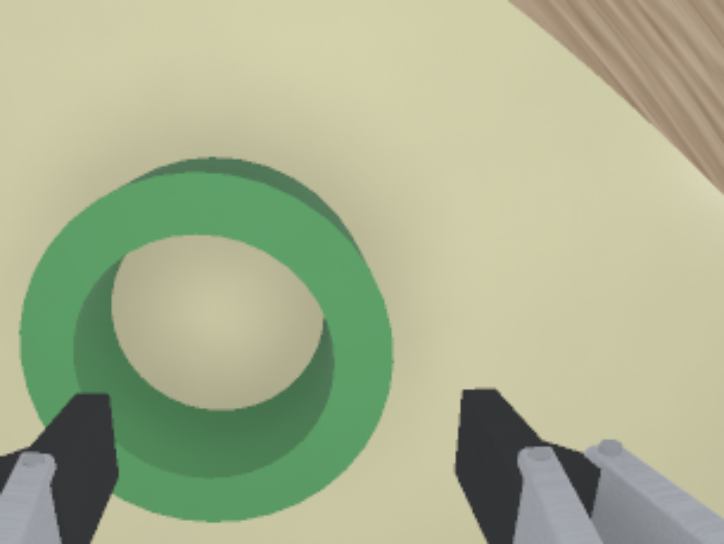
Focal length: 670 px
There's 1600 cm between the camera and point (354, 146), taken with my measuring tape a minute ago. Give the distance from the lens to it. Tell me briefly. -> That 1600 cm doesn't fit this picture. I'd estimate 22.3 cm.
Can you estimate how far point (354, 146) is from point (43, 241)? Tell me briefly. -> My estimate is 11.4 cm.
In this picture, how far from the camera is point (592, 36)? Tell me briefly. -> 22.3 cm.
